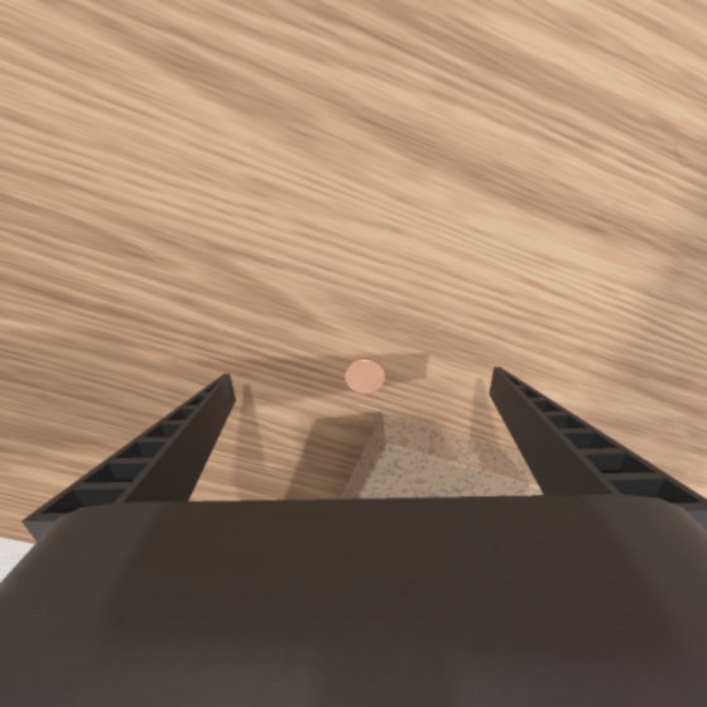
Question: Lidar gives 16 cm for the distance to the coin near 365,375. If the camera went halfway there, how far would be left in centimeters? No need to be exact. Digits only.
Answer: 8

